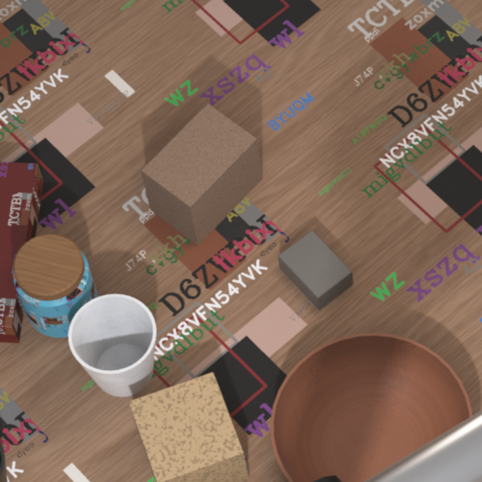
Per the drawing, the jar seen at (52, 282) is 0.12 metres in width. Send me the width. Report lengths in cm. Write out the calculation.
True span = 12.0 cm (as stated)
Answer: 12.0 cm
